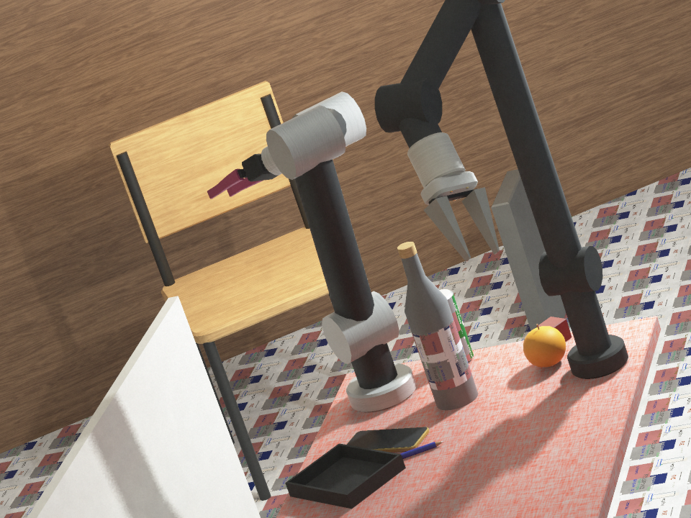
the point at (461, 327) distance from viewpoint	4.93 m
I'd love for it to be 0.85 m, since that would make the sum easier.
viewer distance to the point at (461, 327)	4.93 m
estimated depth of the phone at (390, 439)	4.74 m
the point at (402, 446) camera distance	4.7 m
